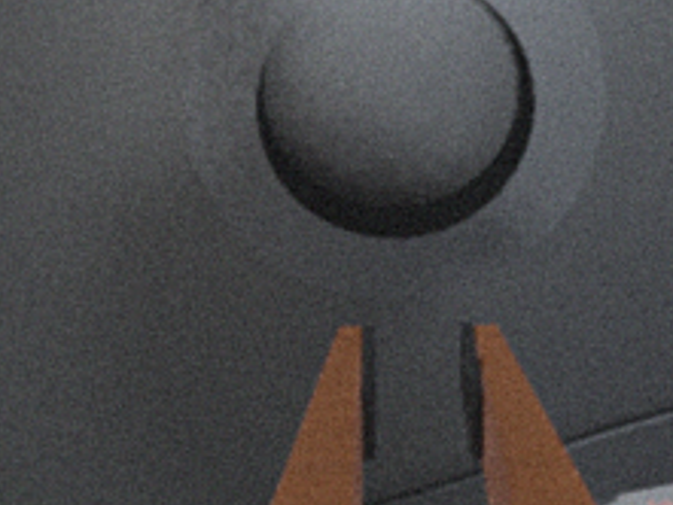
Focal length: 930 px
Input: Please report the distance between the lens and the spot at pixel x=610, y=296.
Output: 30 cm.
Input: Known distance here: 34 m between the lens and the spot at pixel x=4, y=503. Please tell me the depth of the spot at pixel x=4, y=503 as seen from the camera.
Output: It looks closer to 33.5 cm, so I'd double-check that 34 m.
